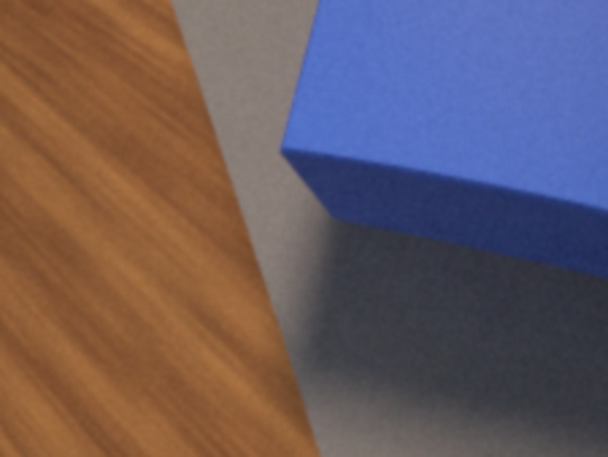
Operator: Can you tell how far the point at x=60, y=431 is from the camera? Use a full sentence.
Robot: The camera sees the point at x=60, y=431 at a depth of 0.163 m.
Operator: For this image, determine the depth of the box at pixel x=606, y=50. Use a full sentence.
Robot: The depth of the box at pixel x=606, y=50 is 0.102 m.
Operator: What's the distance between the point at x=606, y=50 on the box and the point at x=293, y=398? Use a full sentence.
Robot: Between the point at x=606, y=50 on the box and the point at x=293, y=398, the distance is 0.103 m.
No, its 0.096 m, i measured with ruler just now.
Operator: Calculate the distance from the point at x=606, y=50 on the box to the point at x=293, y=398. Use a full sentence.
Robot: Measured in 3D, the distance from the point at x=606, y=50 on the box to the point at x=293, y=398 is 0.096 m.
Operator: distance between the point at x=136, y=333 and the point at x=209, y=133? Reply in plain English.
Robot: Straight-line distance, the point at x=136, y=333 to the point at x=209, y=133: 0.053 m.
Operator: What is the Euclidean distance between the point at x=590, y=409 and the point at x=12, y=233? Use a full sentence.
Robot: A straight line from the point at x=590, y=409 to the point at x=12, y=233 would be 0.155 m long.
